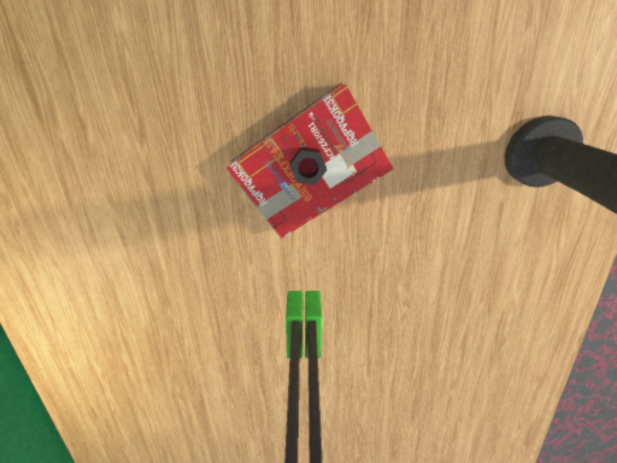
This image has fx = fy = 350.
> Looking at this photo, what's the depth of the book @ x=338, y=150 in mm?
about 416 millimetres
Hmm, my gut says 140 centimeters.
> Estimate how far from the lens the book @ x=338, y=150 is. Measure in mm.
about 416 millimetres
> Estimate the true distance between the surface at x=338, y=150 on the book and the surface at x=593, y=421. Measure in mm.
about 2233 millimetres
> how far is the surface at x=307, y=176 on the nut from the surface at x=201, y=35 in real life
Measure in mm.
about 198 millimetres
